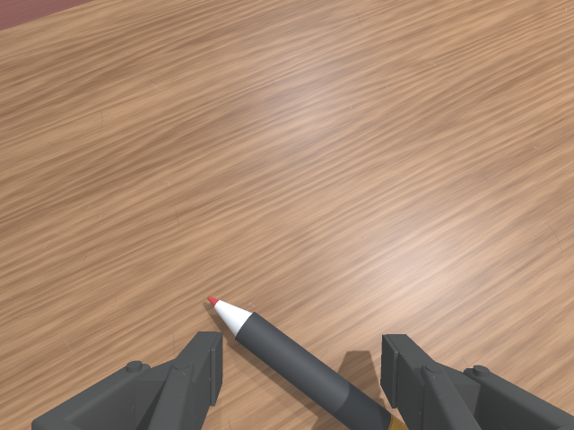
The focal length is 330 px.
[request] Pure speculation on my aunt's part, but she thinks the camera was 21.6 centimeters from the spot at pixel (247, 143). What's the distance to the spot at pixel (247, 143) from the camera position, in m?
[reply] 0.203
